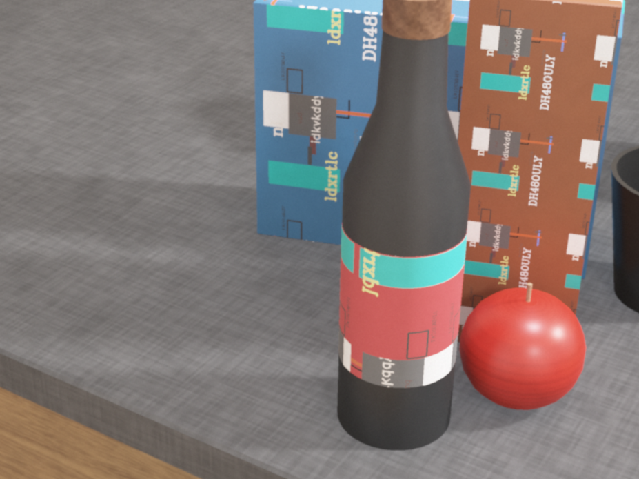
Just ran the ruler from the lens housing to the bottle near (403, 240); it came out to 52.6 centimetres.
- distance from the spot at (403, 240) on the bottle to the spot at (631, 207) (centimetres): 19.7
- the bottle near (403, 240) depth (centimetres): 52.6
